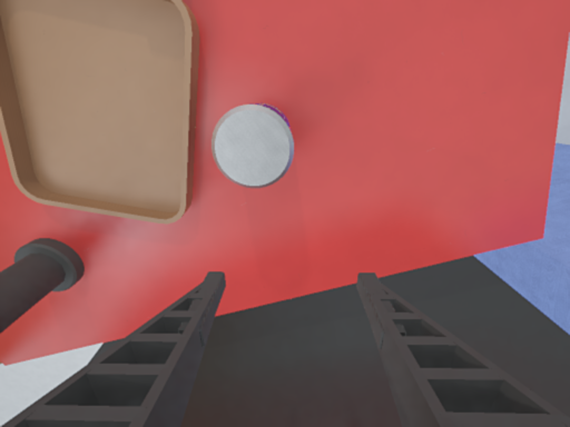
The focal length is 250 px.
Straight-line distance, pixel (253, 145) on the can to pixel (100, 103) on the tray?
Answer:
approx. 225 millimeters
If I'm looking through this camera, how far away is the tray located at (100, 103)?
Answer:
approx. 306 millimeters
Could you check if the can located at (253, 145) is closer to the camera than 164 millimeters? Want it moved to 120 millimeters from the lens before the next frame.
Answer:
no
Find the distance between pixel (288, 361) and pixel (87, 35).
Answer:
approx. 586 millimeters
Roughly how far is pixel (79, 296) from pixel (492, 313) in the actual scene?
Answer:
approx. 738 millimeters
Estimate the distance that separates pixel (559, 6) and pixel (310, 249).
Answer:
approx. 396 millimeters
